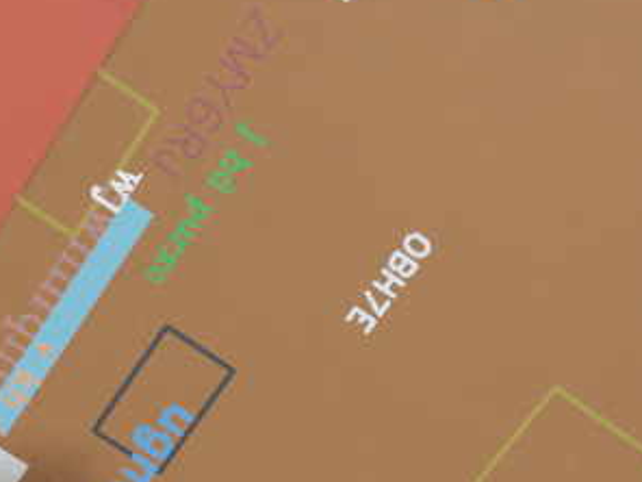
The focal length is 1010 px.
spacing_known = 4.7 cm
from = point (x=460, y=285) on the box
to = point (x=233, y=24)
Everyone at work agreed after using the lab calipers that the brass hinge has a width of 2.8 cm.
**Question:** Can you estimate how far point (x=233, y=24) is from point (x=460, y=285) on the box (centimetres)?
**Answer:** 4.7 cm.

